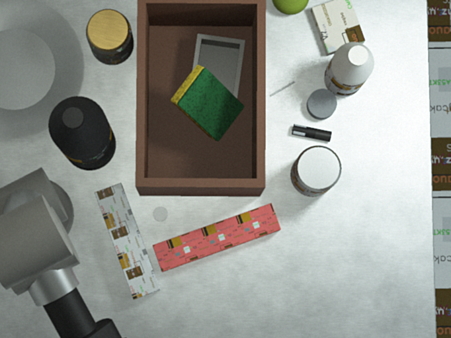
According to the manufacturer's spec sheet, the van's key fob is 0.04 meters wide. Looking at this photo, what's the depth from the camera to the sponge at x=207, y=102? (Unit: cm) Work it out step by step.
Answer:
True size: about 7.6 cm
Edges: (192, 120), (224, 85)
Size in pixels = sqrt((224 - 192)^2 + (120 - 85)^2) = 47 px
Focal length: about 1310 px
Depth = focal length * true size / size in pixels = 1310 * 7.6 / 47 = 211.8 cm
